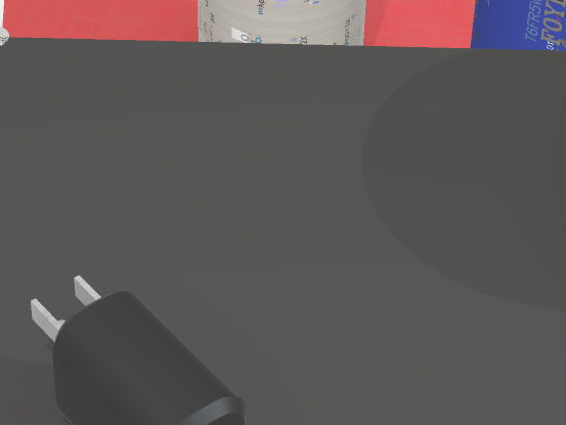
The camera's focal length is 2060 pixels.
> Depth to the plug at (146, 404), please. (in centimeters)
Maybe 46.1cm.
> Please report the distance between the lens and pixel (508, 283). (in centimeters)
The depth is 54cm.
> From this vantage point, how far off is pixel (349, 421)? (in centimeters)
Approximately 50.5cm.
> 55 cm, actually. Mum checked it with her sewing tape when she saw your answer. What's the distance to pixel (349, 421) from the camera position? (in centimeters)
55cm from the camera.
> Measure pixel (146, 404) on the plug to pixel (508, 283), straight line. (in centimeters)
13.2cm
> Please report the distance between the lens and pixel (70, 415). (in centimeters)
That's 53.3cm.
